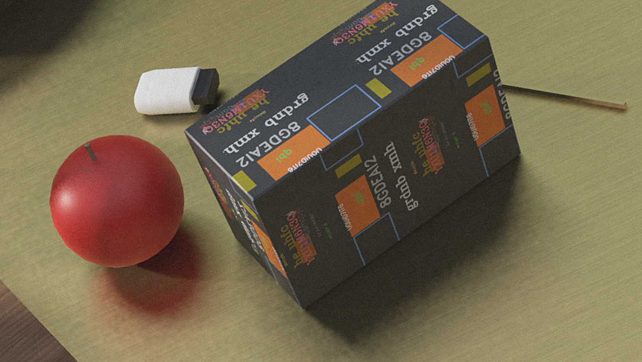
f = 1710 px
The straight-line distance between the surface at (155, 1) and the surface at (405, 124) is 253 mm.
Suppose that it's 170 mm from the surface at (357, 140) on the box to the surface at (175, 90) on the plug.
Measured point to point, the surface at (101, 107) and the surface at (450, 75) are 234 mm apart.
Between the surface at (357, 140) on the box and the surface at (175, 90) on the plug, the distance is 170 mm.
